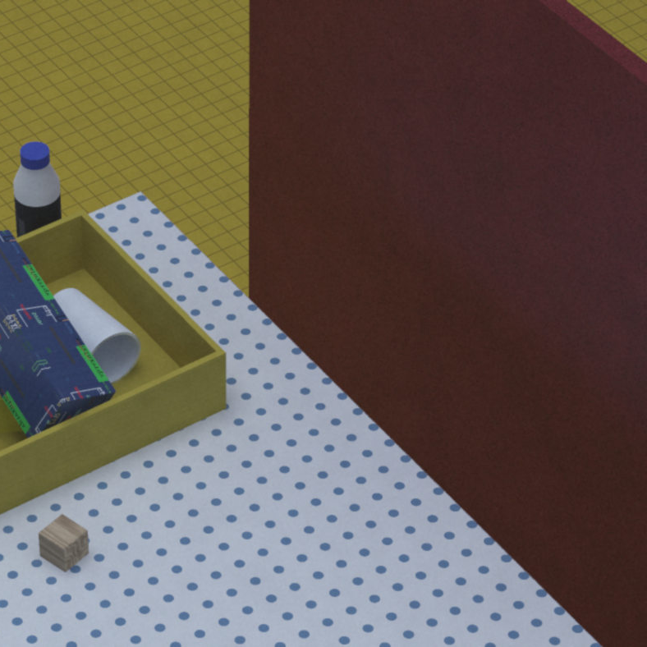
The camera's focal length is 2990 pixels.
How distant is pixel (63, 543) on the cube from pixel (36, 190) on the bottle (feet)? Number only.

1.4

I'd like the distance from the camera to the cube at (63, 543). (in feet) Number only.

9.1

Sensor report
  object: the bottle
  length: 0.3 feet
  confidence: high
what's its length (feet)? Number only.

0.3

